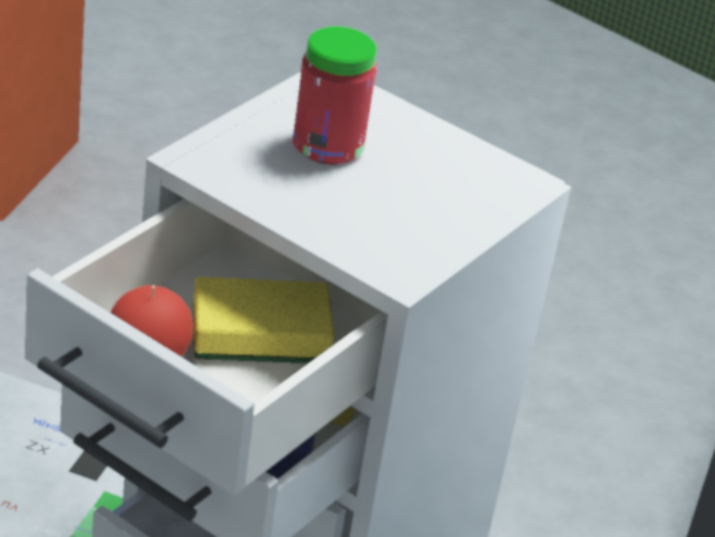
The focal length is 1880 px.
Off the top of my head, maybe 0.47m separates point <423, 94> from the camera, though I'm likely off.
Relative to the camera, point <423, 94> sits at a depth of 4.51m.
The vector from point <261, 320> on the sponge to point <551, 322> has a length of 2.39m.
